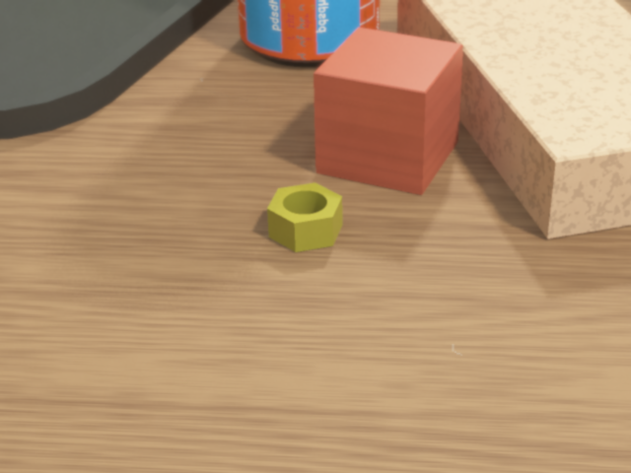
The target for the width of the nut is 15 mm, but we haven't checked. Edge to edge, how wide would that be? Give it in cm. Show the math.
Distance ≈ 33.6 cm
Edge pixels: (268, 219), (341, 215)
Apparent size = √((341 − 268)² + (219 − 215)²) = 73 px
Focal length ≈ 1180 px
True size = distance × apparent size / focal length = 33.6 × 73 / 1180 = 2.1 cm
